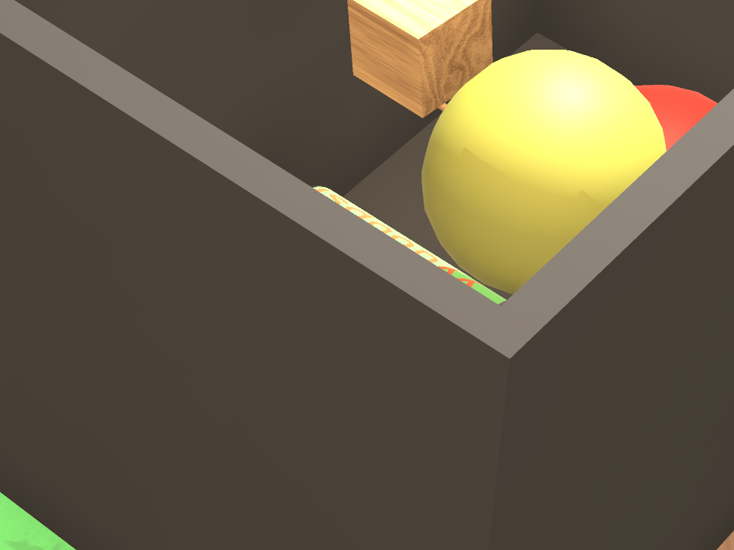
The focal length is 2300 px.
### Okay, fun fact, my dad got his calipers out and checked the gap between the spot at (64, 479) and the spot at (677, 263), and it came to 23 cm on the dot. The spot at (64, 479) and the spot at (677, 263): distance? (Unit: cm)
Between the spot at (64, 479) and the spot at (677, 263), the distance is 23 cm.

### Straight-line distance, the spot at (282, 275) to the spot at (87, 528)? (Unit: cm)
The Euclidean distance from the spot at (282, 275) to the spot at (87, 528) measures 19.7 cm.

